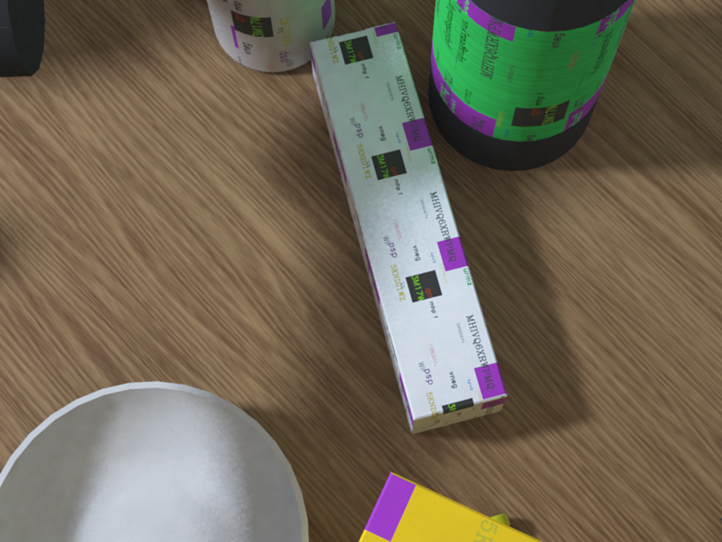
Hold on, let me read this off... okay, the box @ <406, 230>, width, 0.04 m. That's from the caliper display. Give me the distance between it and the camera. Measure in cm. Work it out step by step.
Physical span: about 4.0 cm, as given
Opposite edges: (358, 239), (452, 213)
Span in the image = sqrt((452 - 358)^2 + (239 - 213)^2) = 98 px
Focal length: about 1320 px
Distance = focal length * physical span / span in the image = 1320 * 4.0 / 98 = 53.9 cm
